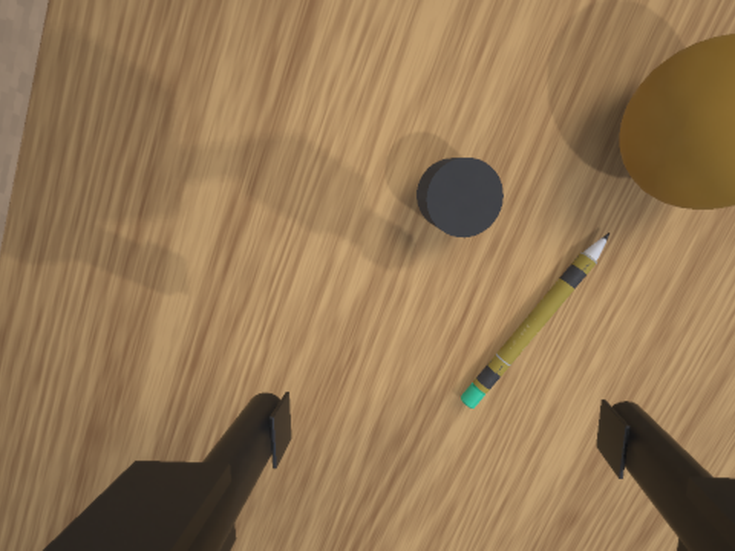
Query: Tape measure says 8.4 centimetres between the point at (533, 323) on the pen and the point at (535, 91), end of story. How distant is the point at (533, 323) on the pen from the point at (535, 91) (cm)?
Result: 8.4
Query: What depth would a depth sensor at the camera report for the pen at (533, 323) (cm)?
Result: 15.5
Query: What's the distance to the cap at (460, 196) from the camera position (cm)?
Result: 12.9
